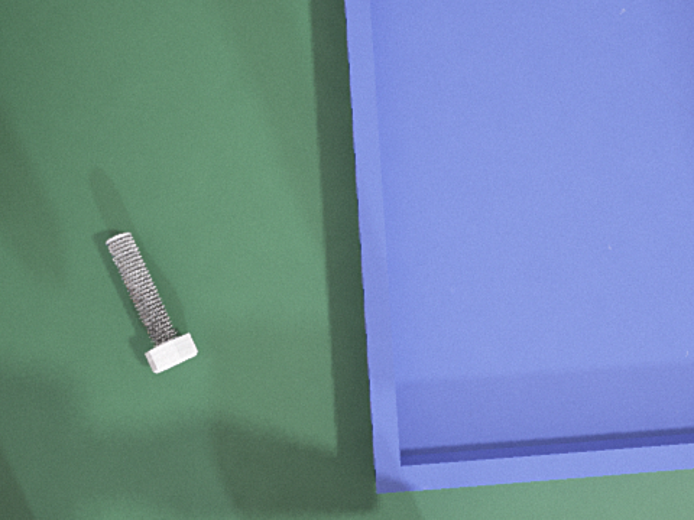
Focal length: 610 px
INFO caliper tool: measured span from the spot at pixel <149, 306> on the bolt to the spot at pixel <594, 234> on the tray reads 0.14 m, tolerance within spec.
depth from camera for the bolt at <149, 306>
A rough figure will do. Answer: 0.19 m
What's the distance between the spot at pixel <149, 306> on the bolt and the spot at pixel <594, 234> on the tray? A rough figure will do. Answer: 0.14 m
